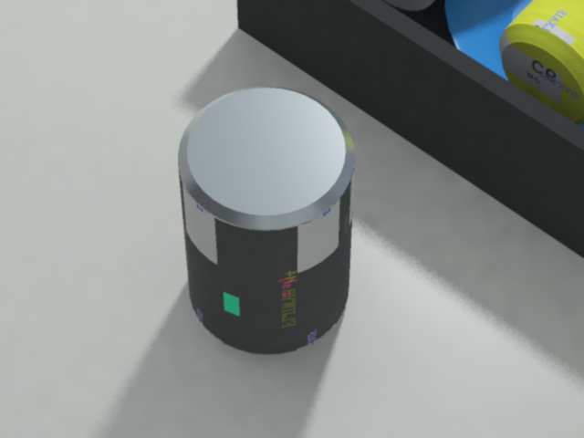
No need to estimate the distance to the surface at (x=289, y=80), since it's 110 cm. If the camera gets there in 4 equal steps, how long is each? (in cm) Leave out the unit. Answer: 27.5
